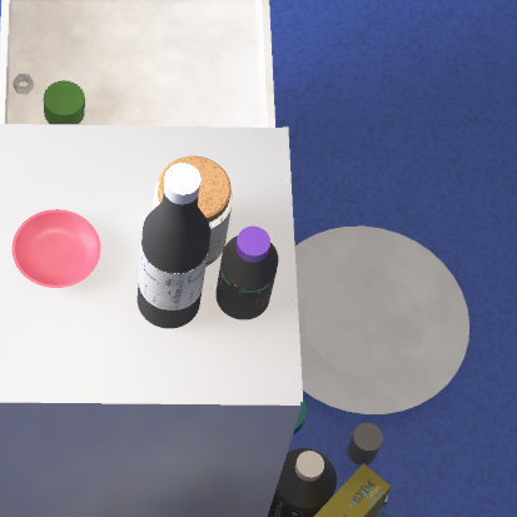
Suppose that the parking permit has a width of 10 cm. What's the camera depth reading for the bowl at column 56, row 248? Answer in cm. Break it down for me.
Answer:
Physical span: about 8.4 cm
Opposite edges: (13, 248), (100, 248)
Apparent span = 100 - 13 = 87 px
Focal length: about 1700 px
Depth = focal length * physical span / apparent span = 1700 * 8.4 / 87 = 164.1 cm
